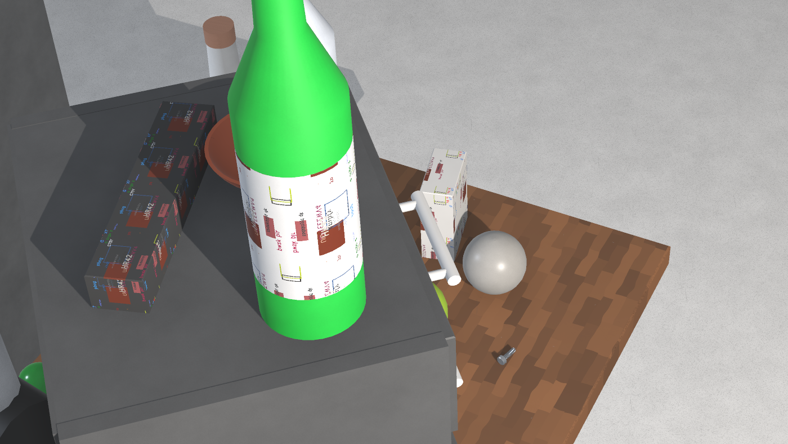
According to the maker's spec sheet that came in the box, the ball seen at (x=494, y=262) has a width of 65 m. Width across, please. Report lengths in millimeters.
Roughly 65 mm. The 65 m figure must have the wrong number or unit.

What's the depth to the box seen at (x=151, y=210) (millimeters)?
1095 mm

